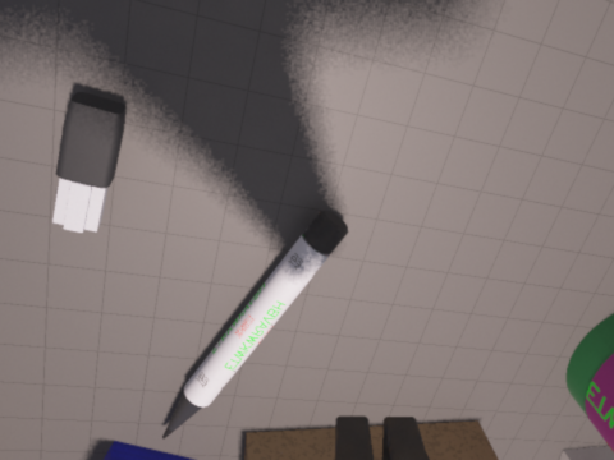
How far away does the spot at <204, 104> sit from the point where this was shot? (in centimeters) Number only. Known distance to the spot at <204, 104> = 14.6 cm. 14.6
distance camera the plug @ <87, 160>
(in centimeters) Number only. 13.8
